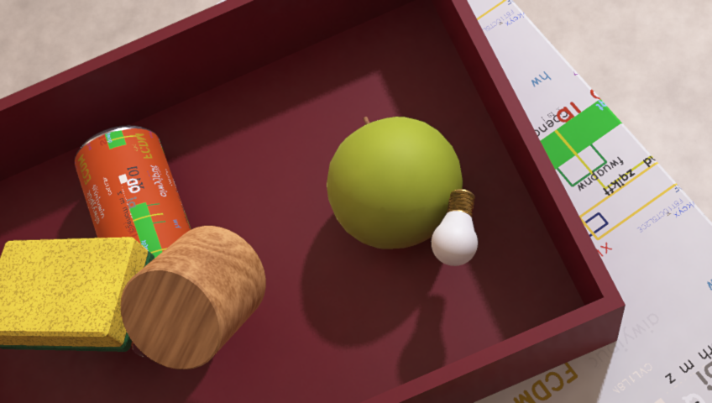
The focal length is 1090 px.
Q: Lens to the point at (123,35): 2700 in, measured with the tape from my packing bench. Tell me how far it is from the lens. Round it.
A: I think there's been a mix-up: it looks like 71 in, not 2700 in.
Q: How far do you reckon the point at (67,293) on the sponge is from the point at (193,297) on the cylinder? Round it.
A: 4 in.
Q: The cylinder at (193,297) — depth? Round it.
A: 21 in.
